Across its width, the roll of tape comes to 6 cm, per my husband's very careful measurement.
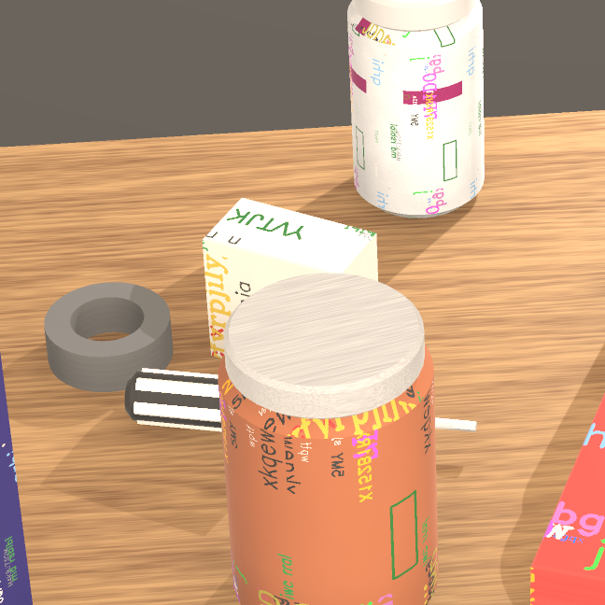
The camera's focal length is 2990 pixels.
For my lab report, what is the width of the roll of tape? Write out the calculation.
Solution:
Actual size = 6.0 cm, as given
So the width is 6.0 cm.
